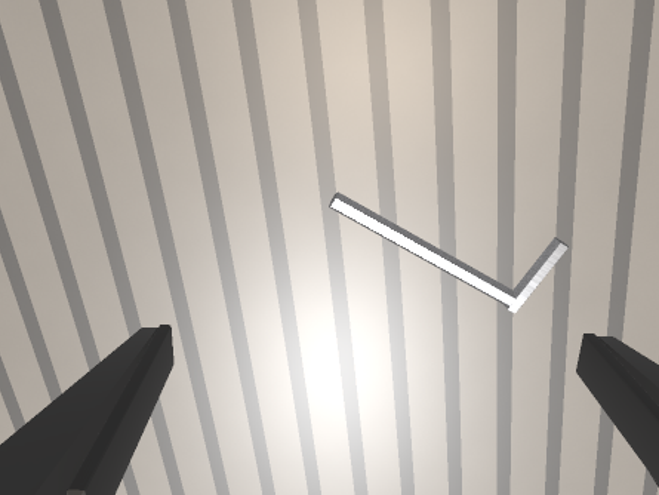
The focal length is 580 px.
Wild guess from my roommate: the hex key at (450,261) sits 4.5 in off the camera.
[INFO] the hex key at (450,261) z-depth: 8.4 in
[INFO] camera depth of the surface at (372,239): 8.6 in
